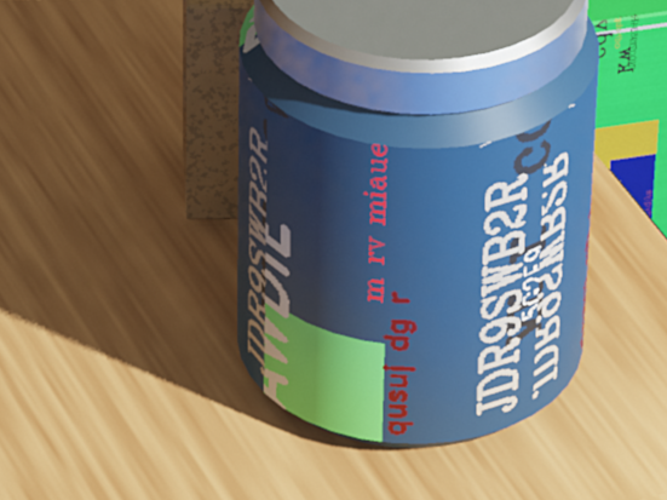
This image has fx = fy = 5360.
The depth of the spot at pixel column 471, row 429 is 1235 mm.
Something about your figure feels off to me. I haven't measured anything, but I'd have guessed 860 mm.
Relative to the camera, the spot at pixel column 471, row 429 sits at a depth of 1235 mm.
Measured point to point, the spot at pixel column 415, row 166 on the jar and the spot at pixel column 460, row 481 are 85 mm apart.
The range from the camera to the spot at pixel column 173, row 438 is 1245 mm.
